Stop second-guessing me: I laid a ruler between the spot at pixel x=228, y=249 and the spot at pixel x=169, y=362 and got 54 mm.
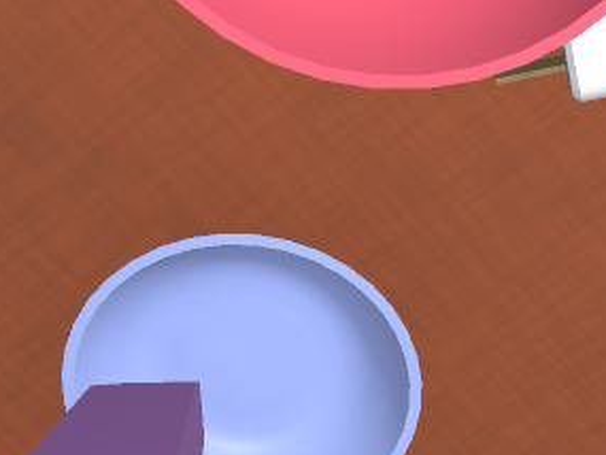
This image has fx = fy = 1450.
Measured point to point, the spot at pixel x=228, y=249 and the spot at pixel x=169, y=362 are 54 mm apart.
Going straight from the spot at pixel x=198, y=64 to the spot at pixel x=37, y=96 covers 51 mm.
